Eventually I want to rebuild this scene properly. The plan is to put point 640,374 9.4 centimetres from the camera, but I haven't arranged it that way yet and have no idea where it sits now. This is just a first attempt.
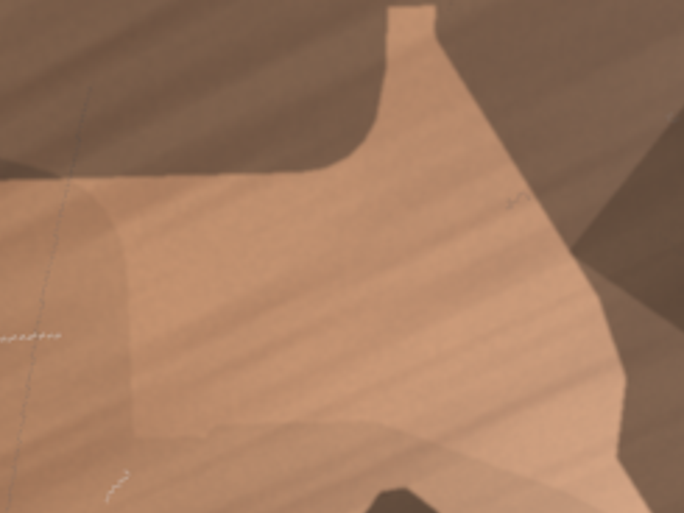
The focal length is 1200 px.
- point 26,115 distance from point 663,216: 5.2 centimetres
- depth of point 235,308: 10 centimetres
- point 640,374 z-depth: 10.4 centimetres
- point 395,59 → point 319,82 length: 0.6 centimetres
